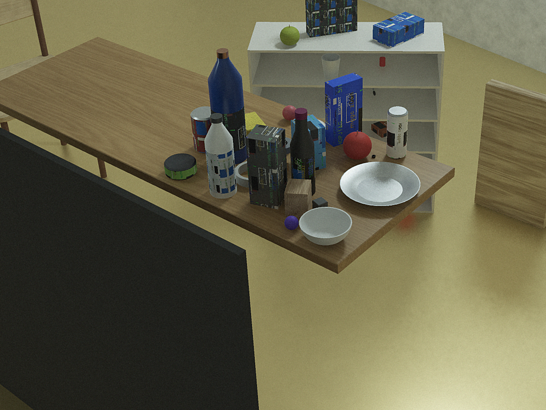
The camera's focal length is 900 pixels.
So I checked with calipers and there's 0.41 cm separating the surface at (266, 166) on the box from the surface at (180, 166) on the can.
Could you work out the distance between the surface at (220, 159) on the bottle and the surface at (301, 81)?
Close to 128 cm.
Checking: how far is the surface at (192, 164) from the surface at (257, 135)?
I get 27 cm.
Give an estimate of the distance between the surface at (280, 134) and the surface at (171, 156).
approx 38 cm
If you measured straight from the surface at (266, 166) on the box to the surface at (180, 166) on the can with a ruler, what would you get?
0.41 cm can't be right. It looks like about 29 cm.
